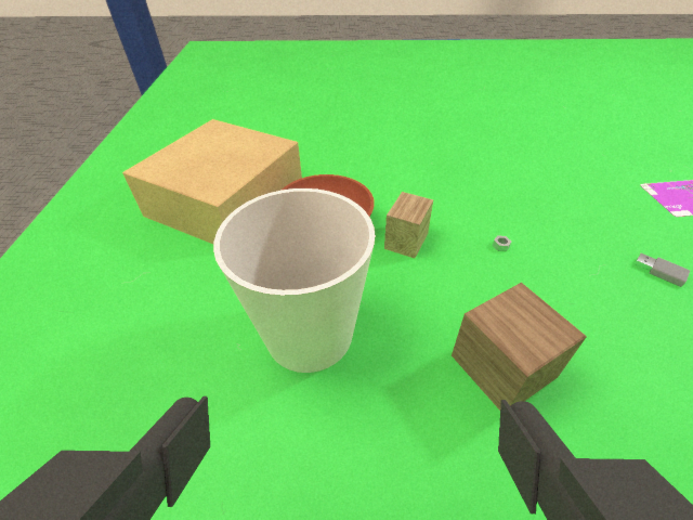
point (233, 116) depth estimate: 52.8 cm
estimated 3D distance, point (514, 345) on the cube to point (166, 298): 24.9 cm
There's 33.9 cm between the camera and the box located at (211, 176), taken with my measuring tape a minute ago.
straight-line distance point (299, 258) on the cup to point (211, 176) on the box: 12.5 cm
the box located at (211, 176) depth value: 33.9 cm
